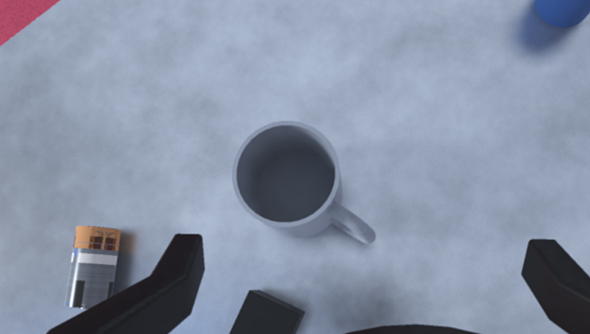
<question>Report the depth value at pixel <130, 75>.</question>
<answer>Roughly 46.5 centimeters.</answer>
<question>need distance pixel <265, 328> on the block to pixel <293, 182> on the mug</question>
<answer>Around 11.8 centimeters, point to point.</answer>
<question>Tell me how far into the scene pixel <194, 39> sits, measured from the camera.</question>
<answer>The camera is 46.6 centimeters from pixel <194, 39>.</answer>
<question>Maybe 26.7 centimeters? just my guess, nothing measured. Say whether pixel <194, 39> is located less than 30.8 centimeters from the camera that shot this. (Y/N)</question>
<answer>N</answer>
